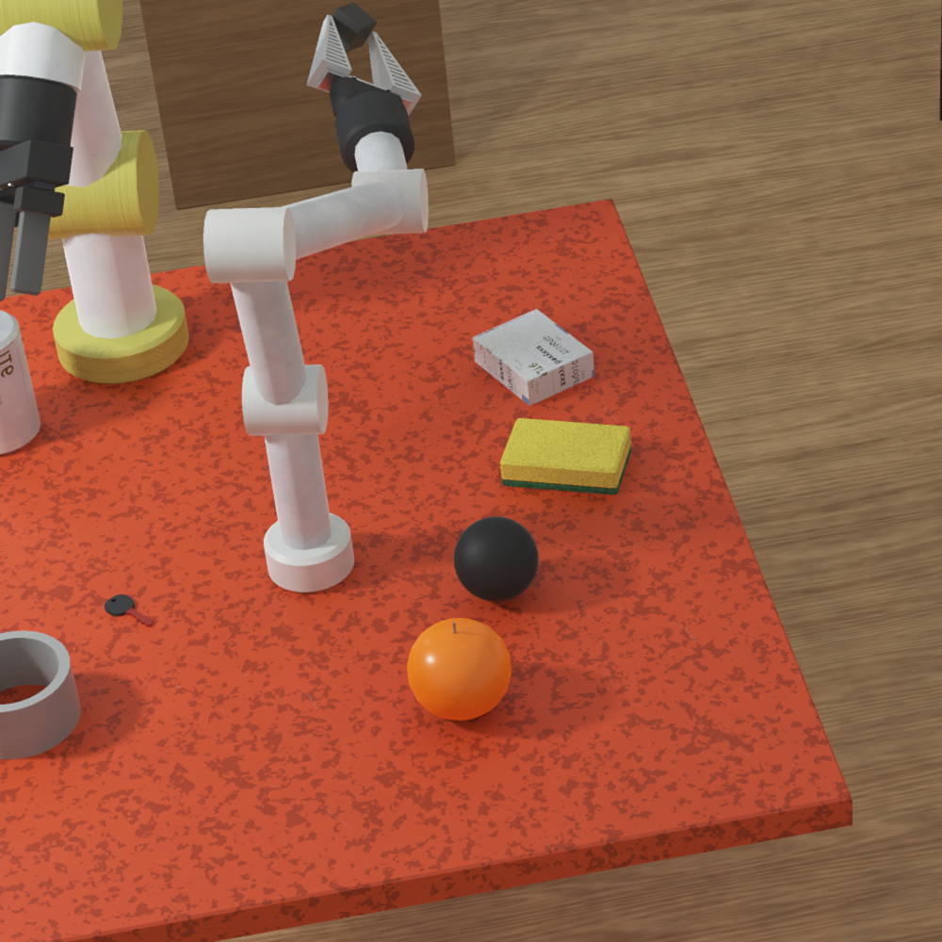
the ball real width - 0.07 meters.
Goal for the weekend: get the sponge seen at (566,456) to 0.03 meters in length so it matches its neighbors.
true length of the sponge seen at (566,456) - 0.1 meters.
